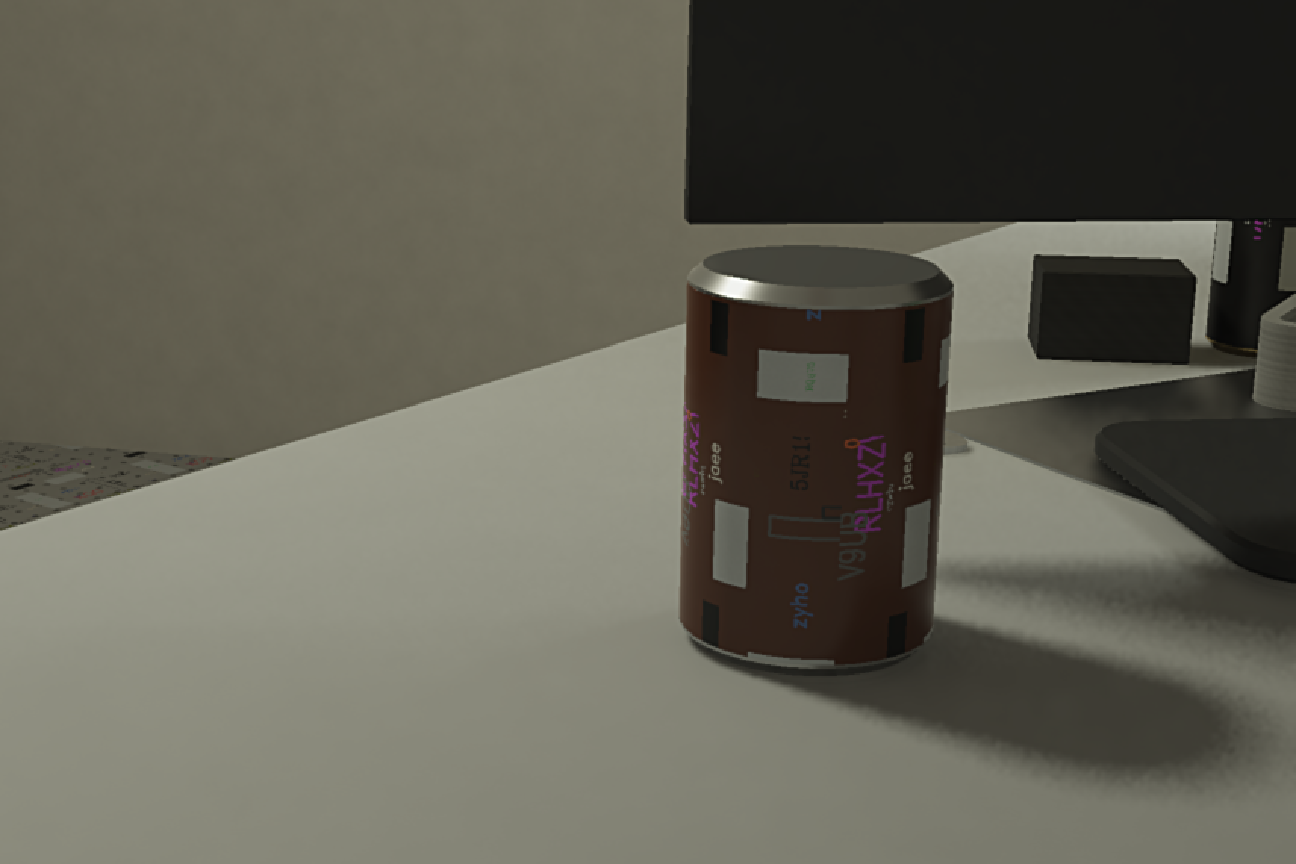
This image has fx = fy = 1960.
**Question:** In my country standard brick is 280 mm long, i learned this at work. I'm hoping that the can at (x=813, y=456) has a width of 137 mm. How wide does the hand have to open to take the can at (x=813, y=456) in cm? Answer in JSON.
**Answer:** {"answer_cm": 7.2}

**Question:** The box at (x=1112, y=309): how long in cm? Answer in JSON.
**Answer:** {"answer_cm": 7.3}

